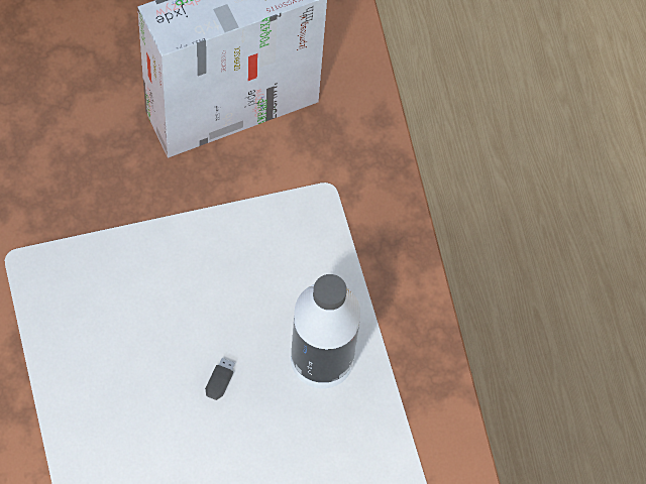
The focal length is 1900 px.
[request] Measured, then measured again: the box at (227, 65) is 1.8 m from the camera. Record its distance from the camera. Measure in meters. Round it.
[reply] 1.8 m
